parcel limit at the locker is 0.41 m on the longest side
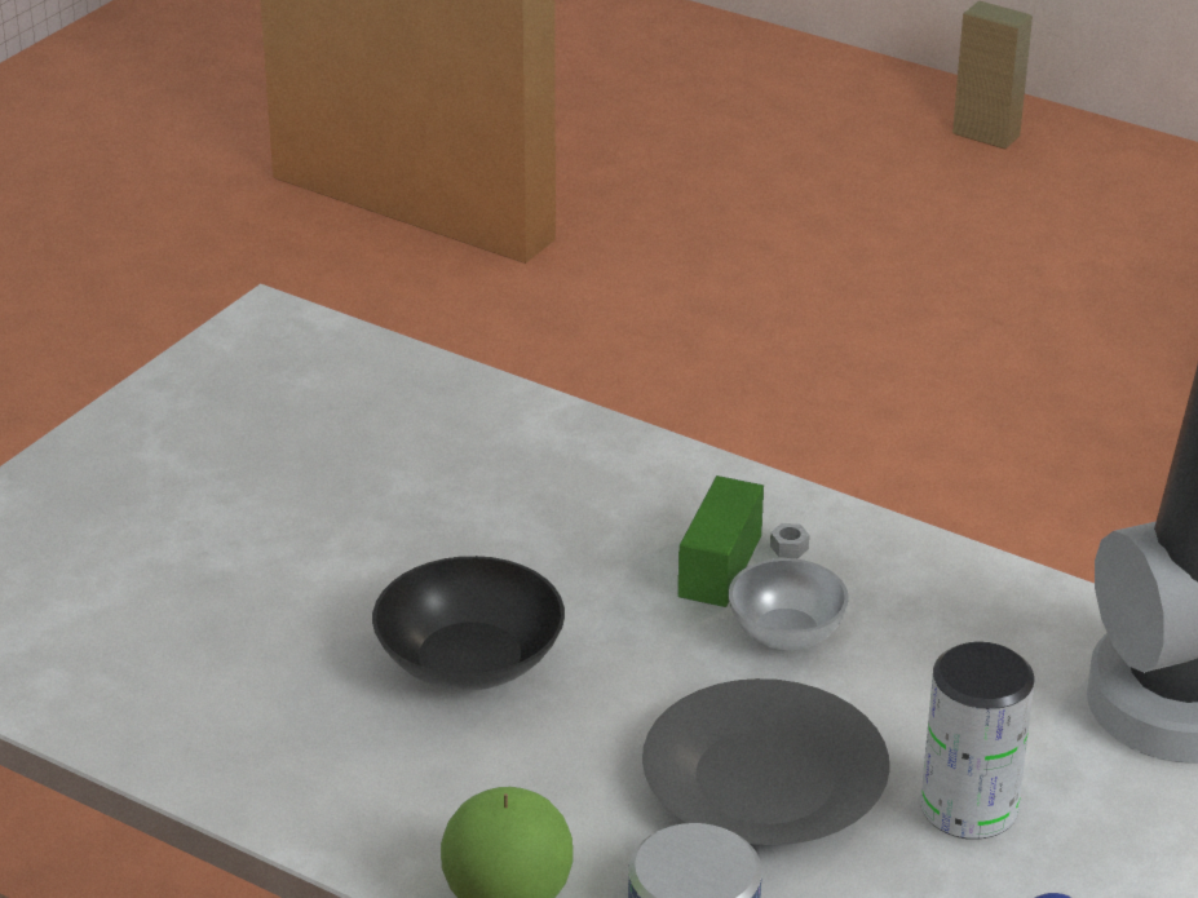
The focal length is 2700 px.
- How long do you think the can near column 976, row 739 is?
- 0.13 m
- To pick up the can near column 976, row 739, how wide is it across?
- 0.06 m
